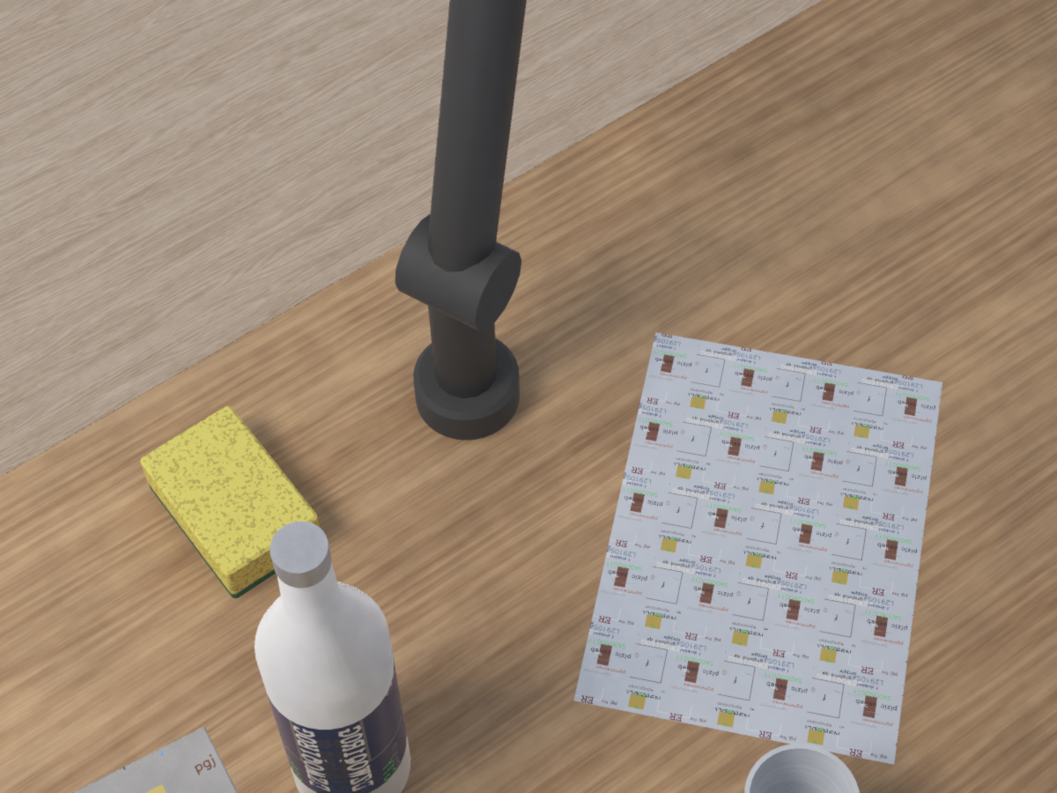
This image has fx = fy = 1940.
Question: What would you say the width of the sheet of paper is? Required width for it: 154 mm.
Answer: roughly 210 mm

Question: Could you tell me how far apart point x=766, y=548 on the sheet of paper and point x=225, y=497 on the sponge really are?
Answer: roughly 370 mm

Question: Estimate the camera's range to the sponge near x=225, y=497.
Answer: roughly 1310 mm

